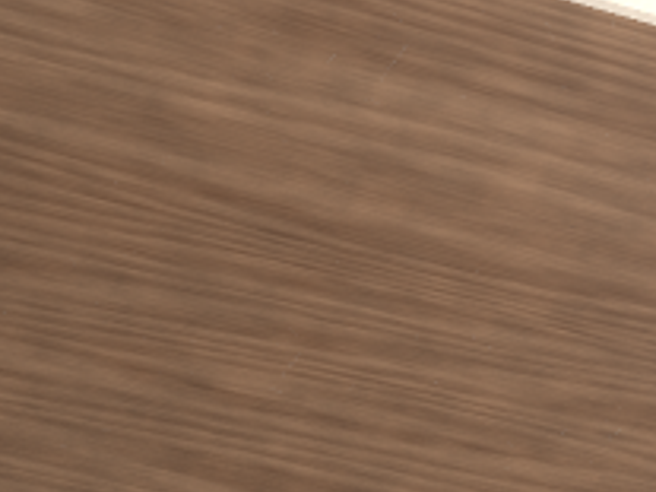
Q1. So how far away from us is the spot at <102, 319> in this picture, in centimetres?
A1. Estimated at 123.4 cm.

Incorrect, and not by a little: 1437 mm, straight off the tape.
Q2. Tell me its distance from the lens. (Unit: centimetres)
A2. 143.7 cm, going by the figure you gave.

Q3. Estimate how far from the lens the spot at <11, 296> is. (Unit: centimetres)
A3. 142.4 cm from the camera.

